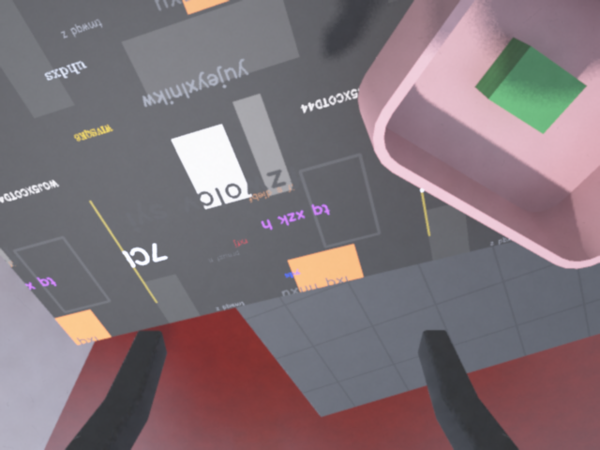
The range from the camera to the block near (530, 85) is 19.3 centimetres.
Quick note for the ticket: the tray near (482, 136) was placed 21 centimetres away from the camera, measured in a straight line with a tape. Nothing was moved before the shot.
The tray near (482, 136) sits 21 centimetres from the camera.
